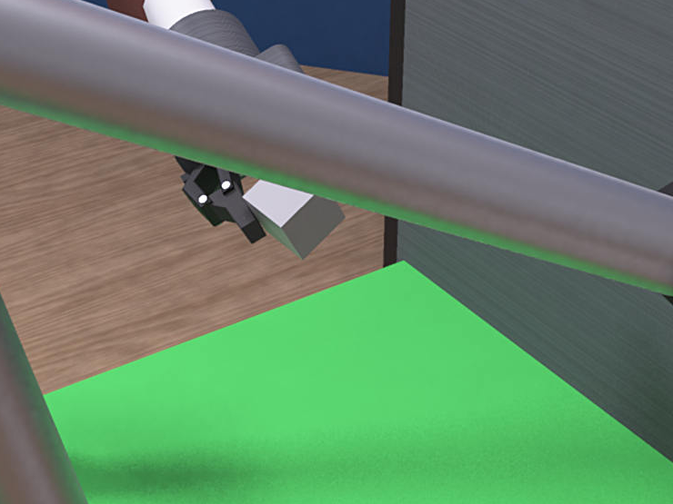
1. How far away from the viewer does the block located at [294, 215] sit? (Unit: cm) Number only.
69.1
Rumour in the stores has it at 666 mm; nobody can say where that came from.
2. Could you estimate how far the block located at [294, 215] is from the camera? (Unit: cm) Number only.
69.1
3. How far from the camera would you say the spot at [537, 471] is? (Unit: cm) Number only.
106.9
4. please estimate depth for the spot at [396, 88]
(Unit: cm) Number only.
245.8
